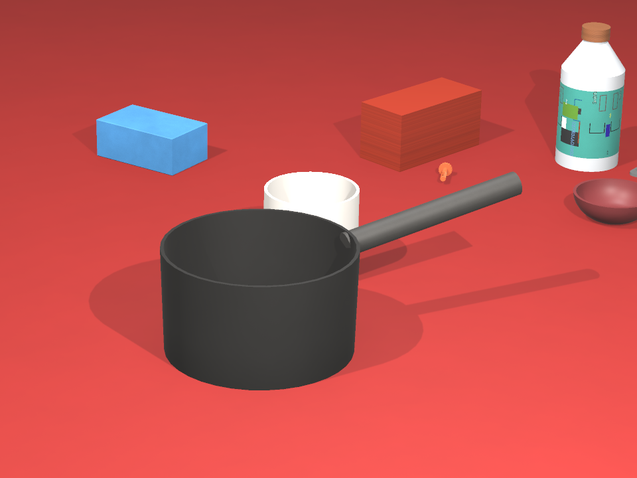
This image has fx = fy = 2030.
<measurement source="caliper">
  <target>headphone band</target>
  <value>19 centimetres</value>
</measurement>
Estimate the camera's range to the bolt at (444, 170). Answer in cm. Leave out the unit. 214
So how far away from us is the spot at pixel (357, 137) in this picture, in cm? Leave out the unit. 225
